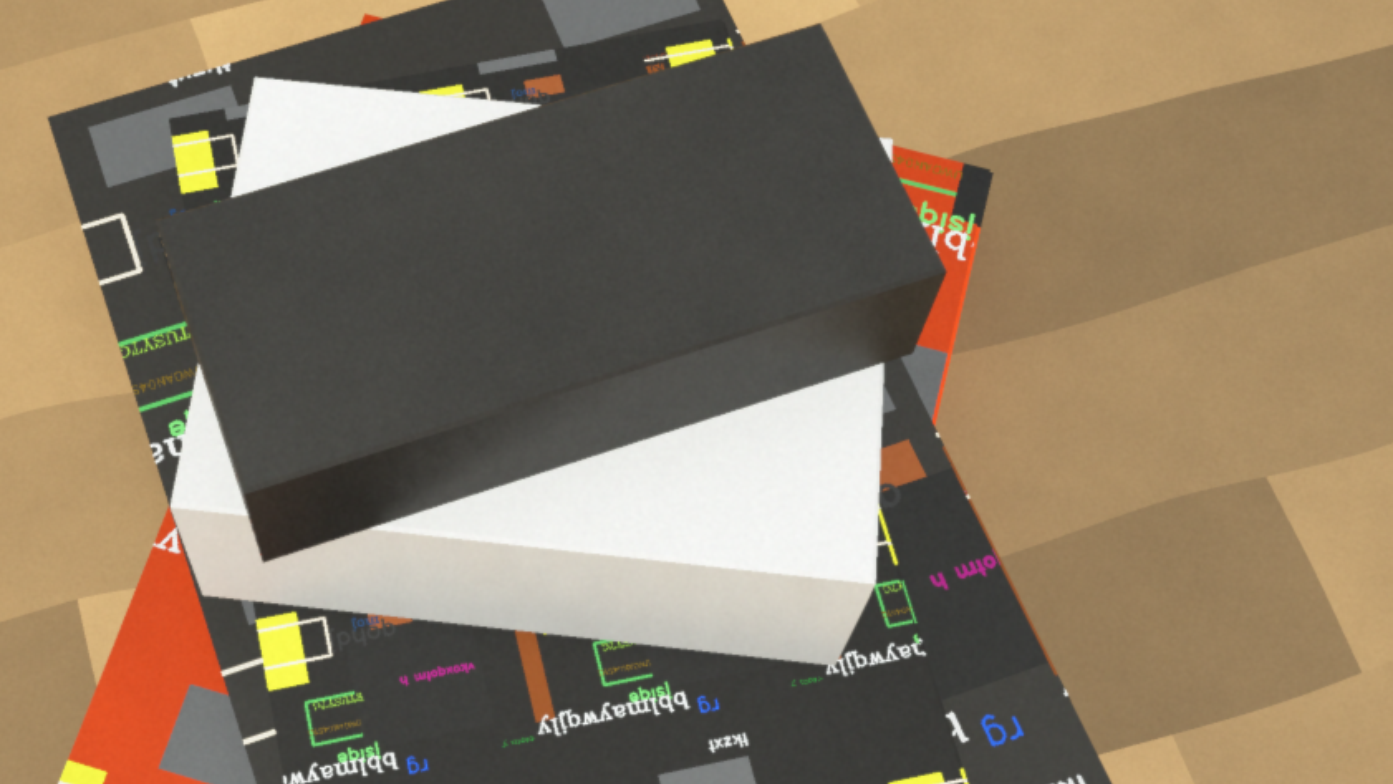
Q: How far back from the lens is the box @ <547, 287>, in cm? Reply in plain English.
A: It's about 35.8 cm away.
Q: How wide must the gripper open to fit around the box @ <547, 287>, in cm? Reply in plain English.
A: About 6.3 cm.
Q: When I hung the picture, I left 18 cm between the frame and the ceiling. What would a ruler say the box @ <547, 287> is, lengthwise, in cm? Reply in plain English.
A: 12.9 cm or so.
